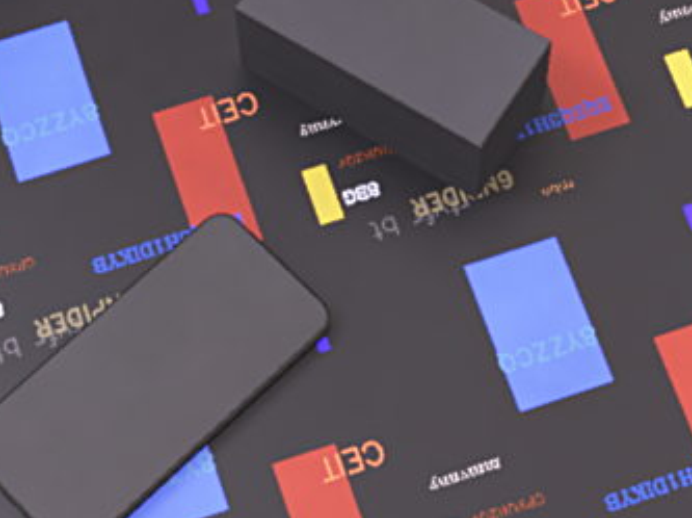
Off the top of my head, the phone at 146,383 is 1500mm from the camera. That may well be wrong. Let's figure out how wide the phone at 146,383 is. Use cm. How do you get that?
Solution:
Depth ≈ 110.3 cm
Opposite edges: (92, 321), (204, 443)
Size in pixels = √((204 - 92)² + (443 - 321)²) = 166 px
Focal length ≈ 2600 px
Actual size = depth × size in pixels / focal length = 110.3 × 166 / 2600 = 7.0 cm
